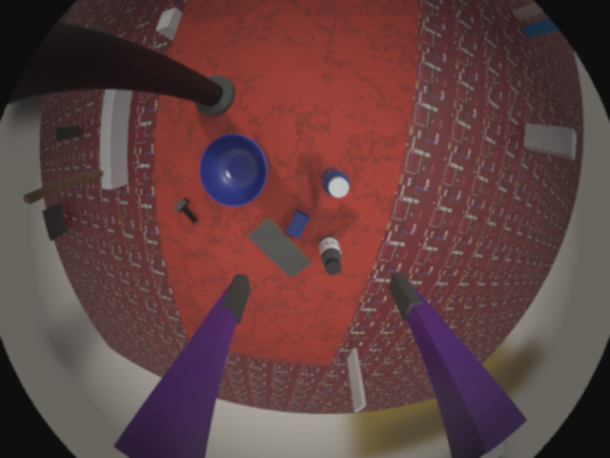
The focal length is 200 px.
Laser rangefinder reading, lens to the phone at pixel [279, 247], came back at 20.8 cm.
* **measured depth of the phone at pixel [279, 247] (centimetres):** 20.8
